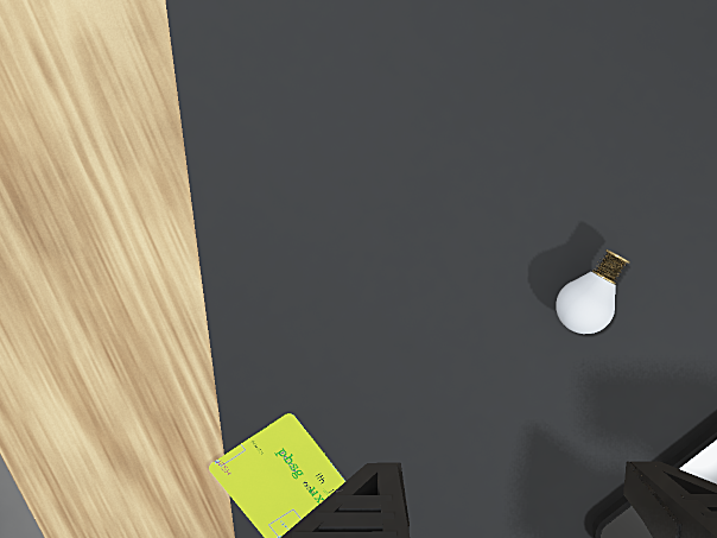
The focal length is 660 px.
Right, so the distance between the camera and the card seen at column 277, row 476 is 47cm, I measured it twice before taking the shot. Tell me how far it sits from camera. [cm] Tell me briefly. It's 47 cm, as stated.
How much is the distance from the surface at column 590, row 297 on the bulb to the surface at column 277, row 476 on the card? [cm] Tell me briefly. It comes to 24.7 cm.
